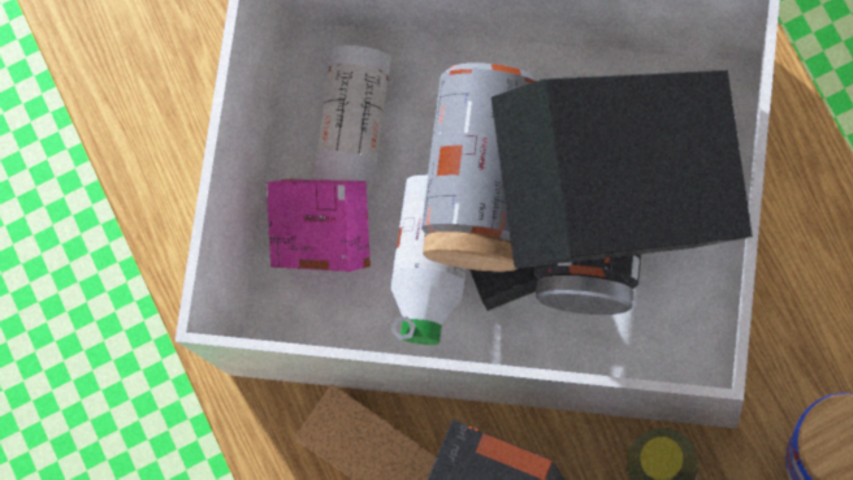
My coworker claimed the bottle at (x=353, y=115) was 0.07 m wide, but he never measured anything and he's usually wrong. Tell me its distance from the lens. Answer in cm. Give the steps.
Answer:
Real size ≈ 4.7 cm
Edges: (322, 113), (381, 121)
Size in the image = √((381 - 322)² + (121 - 113)²) = 60 px
Focal length ≈ 1980 px
Distance = focal length × real size / size in the image = 1980 × 4.7 / 60 = 155.1 cm
